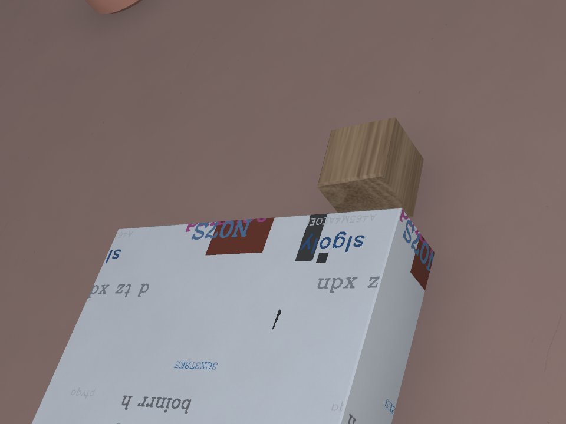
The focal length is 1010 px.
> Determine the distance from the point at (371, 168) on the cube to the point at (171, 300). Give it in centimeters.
They're about 12cm apart.
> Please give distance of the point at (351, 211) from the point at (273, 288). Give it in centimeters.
Approximately 6.8cm.
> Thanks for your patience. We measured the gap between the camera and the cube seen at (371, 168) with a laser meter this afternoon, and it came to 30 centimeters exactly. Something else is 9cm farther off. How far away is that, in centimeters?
That comes to 39cm.
